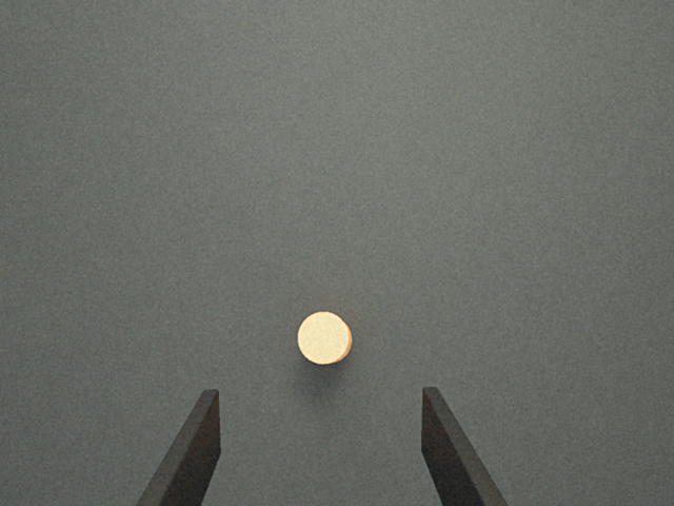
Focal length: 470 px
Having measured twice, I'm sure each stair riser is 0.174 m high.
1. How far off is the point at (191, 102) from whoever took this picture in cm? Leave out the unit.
30.2
